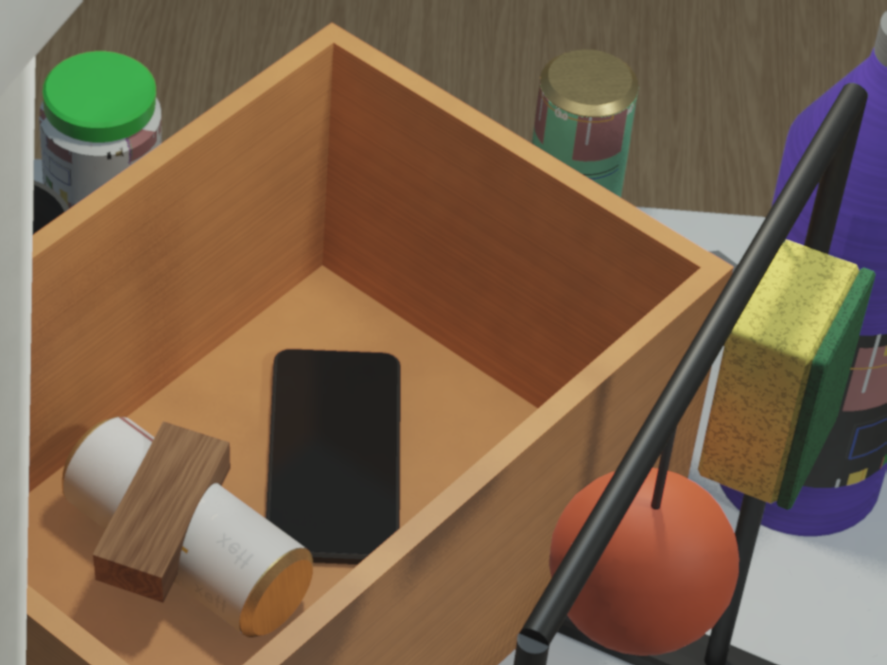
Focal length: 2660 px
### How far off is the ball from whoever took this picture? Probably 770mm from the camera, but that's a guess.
Relative to the camera, the ball sits at a depth of 975mm.

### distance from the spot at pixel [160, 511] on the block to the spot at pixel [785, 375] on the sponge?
A straight line from the spot at pixel [160, 511] on the block to the spot at pixel [785, 375] on the sponge would be 423mm long.

